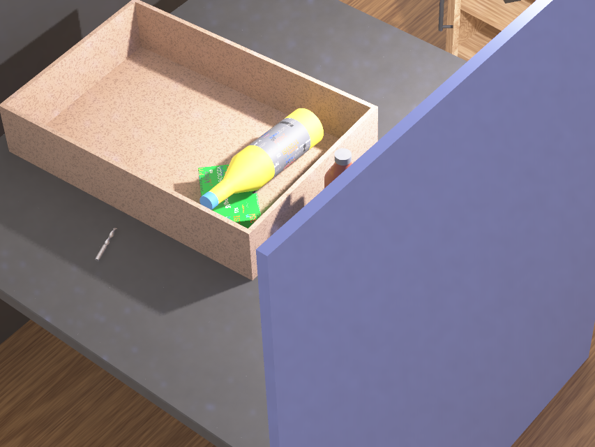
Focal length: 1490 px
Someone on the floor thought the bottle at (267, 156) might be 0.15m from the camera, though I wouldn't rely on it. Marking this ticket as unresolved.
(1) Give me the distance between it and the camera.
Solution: It's about 2.73m away.
